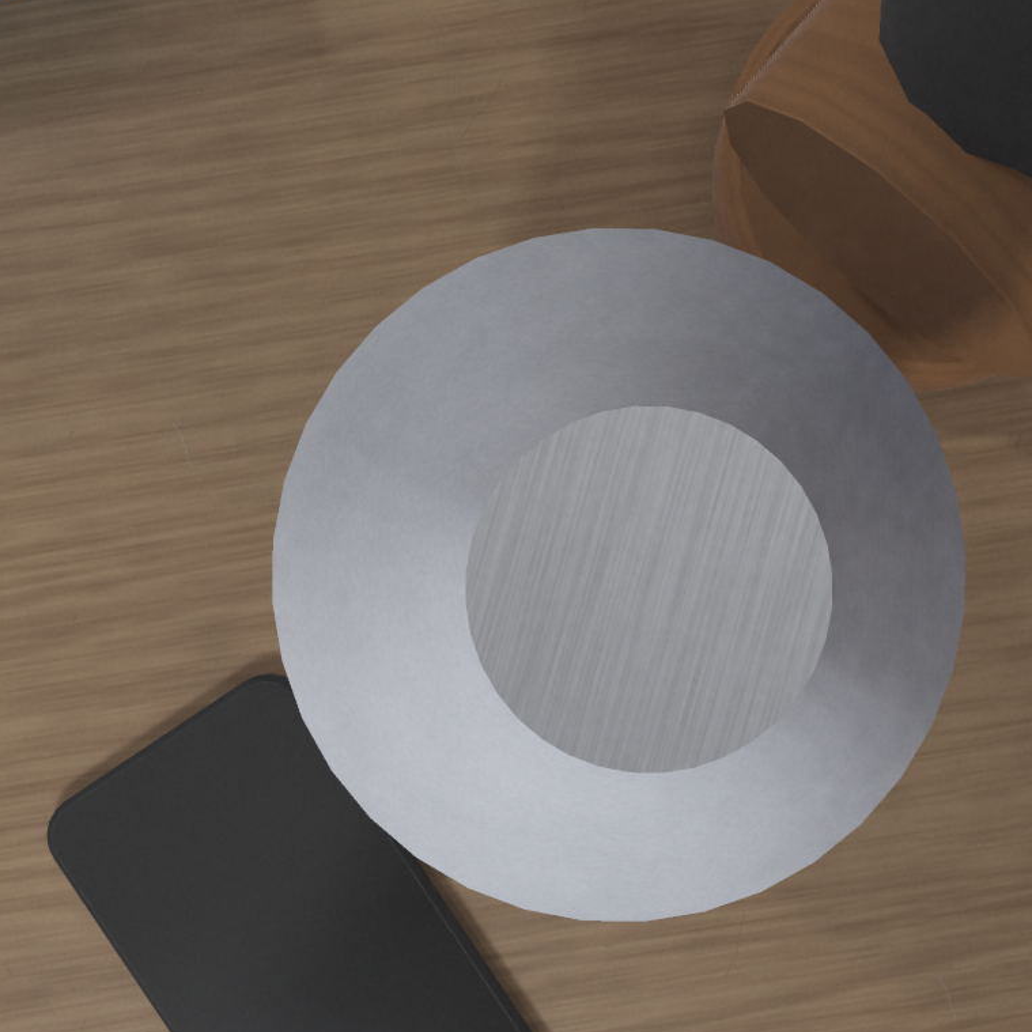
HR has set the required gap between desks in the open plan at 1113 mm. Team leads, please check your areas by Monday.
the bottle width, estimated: 86 mm
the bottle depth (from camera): 142 mm
